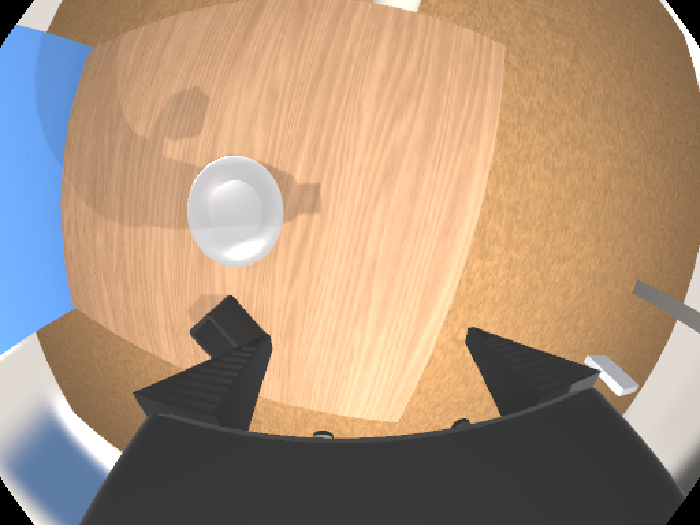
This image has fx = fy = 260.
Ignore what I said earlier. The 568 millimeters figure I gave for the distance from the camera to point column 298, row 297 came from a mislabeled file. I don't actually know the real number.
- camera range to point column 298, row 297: 415 millimeters
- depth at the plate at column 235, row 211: 375 millimeters
